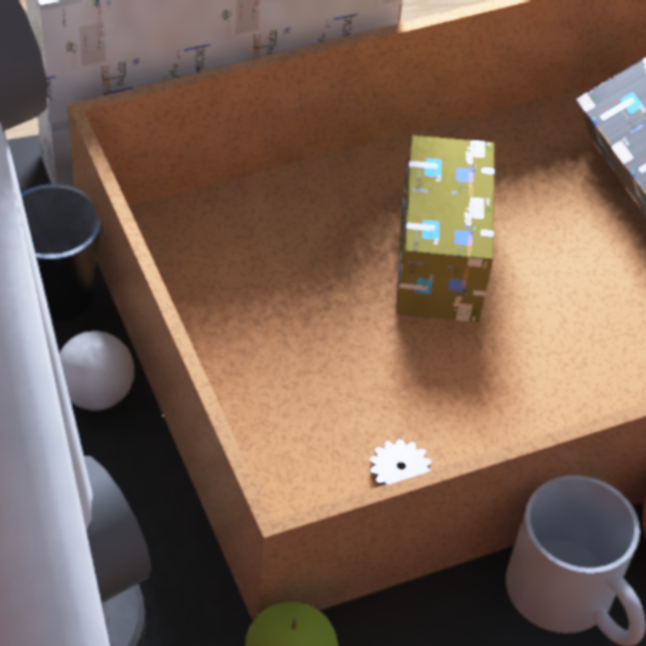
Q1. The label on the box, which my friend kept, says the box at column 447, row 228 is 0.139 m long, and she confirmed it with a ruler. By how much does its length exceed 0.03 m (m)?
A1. 0.109 m

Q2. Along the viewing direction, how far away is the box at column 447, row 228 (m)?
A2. approx. 1.198 m

